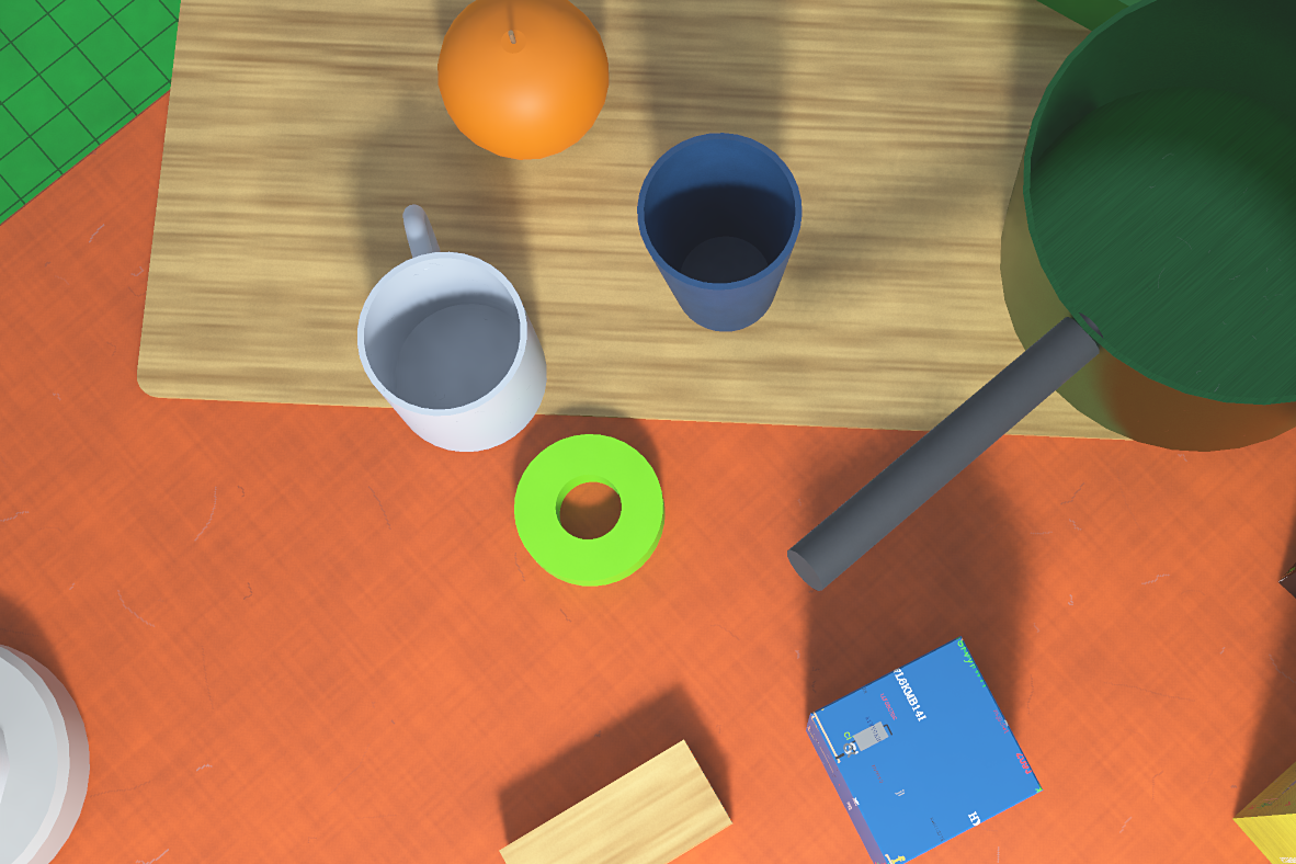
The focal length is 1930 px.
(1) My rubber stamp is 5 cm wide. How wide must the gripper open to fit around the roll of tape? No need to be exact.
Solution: about 7 cm
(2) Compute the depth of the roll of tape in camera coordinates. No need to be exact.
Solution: about 94 cm
